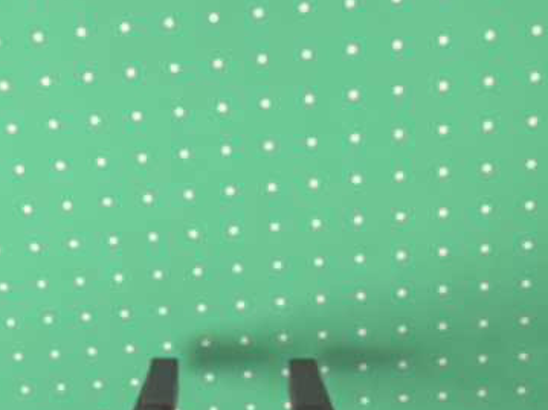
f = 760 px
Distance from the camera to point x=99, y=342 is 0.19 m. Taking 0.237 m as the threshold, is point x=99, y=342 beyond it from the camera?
nope
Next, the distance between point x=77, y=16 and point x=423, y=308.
0.107 m
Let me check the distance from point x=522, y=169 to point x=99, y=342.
Straight line: 0.11 m.
